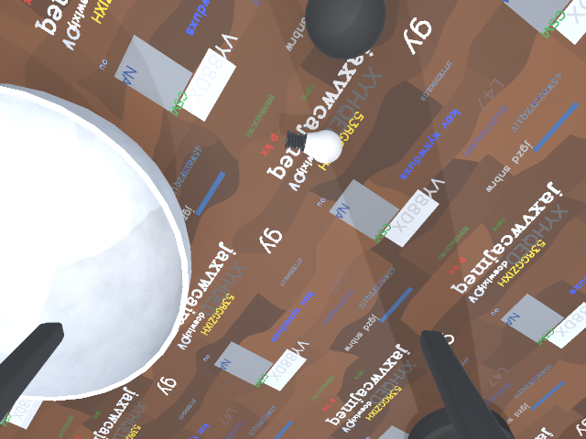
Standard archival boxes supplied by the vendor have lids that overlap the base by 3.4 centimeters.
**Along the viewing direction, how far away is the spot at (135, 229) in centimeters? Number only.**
30

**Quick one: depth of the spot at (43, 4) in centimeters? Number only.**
25.1

